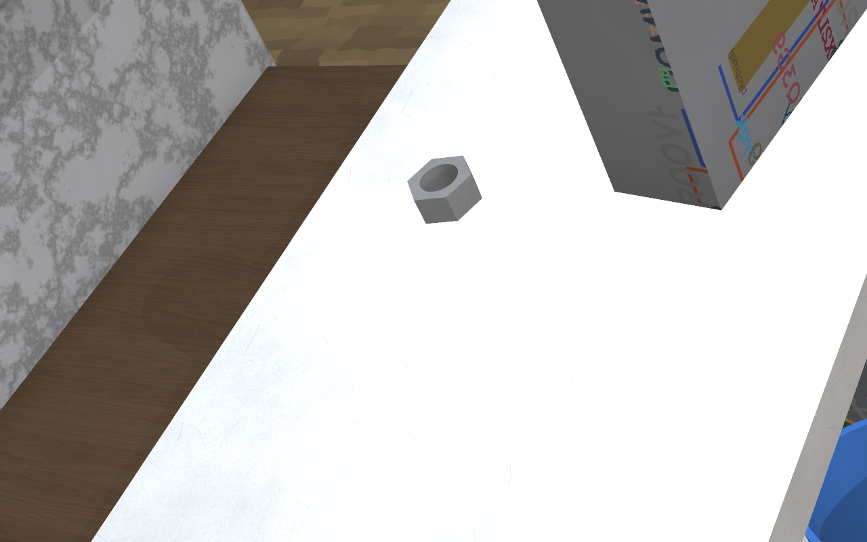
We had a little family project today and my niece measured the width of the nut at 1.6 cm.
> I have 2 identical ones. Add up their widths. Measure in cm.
3.2 cm
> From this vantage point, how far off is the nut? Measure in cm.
41.2 cm
